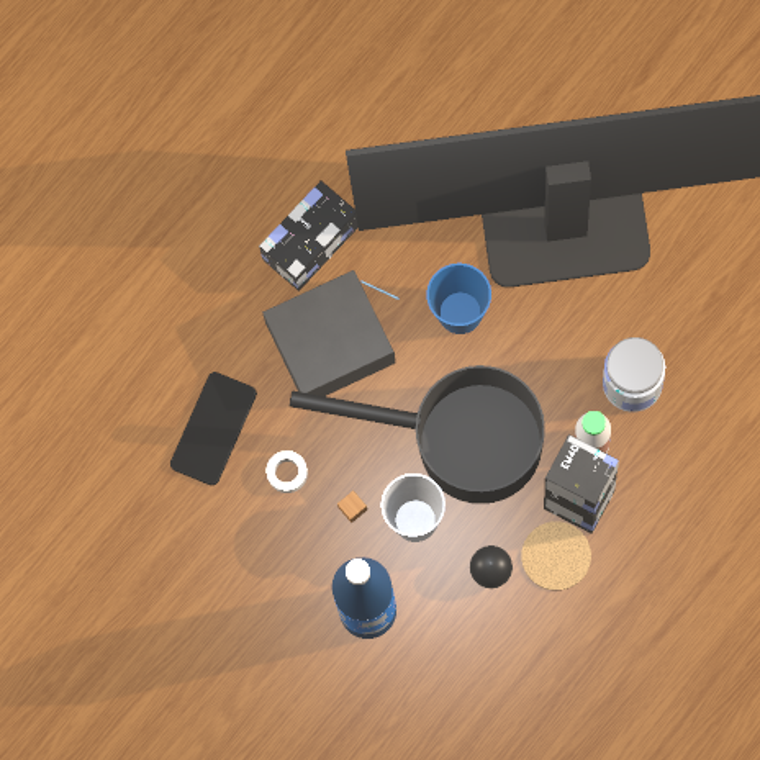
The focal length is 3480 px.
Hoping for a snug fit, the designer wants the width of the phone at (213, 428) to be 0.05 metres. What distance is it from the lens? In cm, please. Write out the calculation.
Real size ≈ 6.8 cm
Endpoints: (190, 418), (237, 439)
Size in the image = √((237 − 190)² + (439 − 418)²) = 51 px
Distance = focal length × real size / size in the image = 3480 × 6.8 / 51 = 464.0 cm
